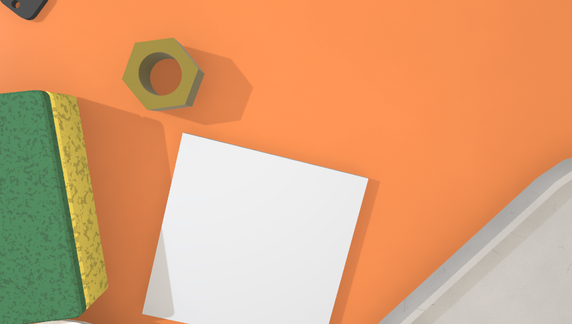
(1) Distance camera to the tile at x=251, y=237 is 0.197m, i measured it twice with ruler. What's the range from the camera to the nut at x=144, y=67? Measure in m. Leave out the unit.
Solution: 0.18
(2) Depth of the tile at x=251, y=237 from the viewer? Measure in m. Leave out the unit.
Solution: 0.197
